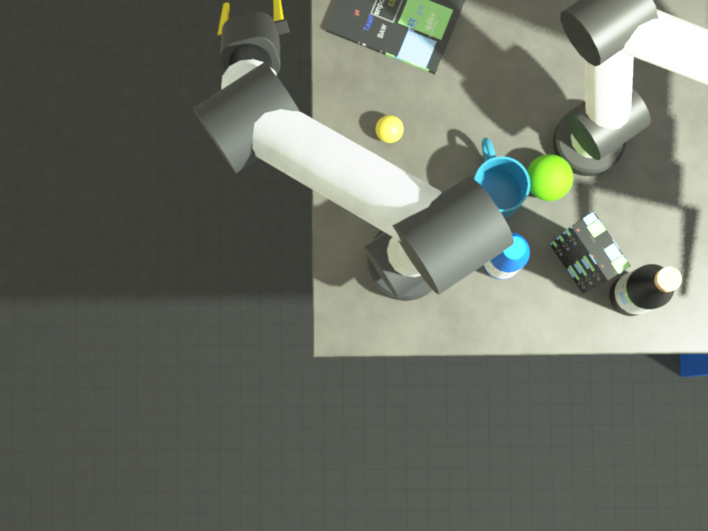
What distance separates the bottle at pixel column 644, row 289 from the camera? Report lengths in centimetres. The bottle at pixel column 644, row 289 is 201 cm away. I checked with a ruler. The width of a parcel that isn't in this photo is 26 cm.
201
